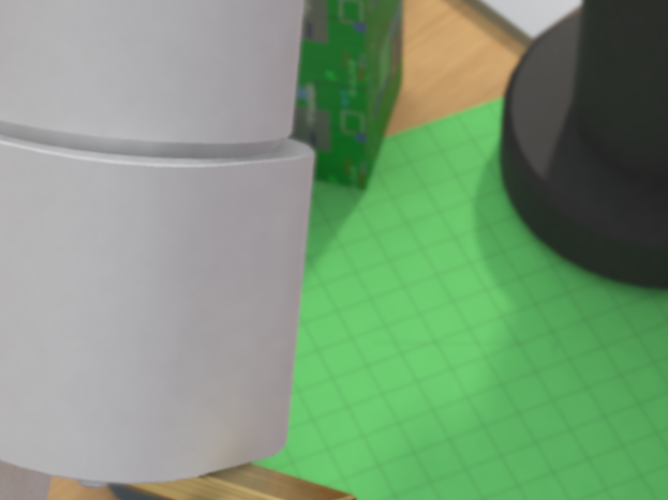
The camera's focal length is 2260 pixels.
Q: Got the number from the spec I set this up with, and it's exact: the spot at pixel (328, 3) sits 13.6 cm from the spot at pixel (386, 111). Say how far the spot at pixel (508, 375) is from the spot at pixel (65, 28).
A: 74.1 cm
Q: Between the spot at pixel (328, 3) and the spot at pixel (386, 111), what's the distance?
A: 13.6 cm
